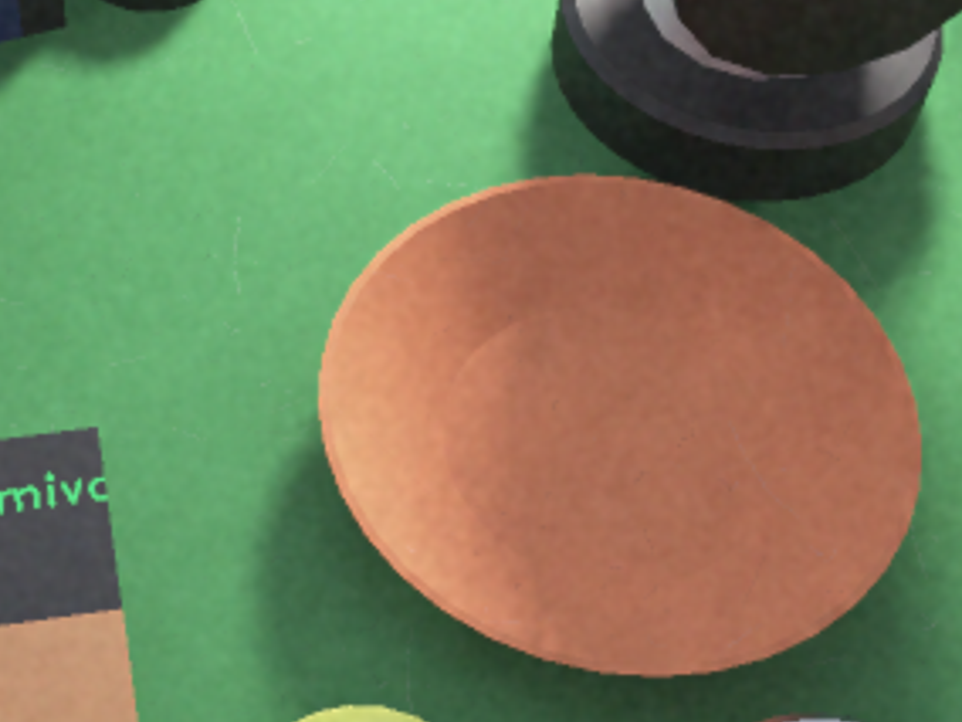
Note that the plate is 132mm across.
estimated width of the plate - 132mm
